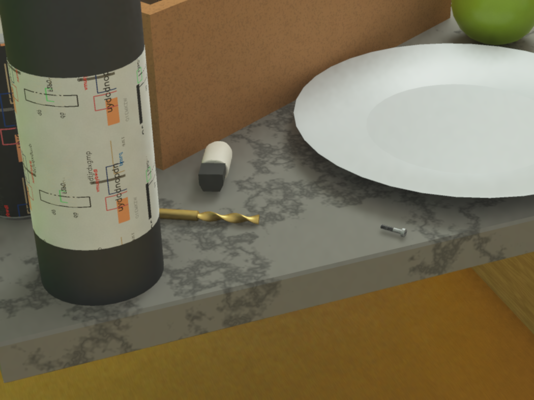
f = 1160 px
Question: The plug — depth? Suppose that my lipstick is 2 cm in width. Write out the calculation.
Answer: Actual span ≈ 2.0 cm
Edge pixels: (201, 163), (228, 170)
Apparent span = √((228 - 201)² + (170 - 163)²) = 28 px
Distance from the camera = focal length × actual span / apparent span = 1160 × 2.0 / 28 = 82.9 cm
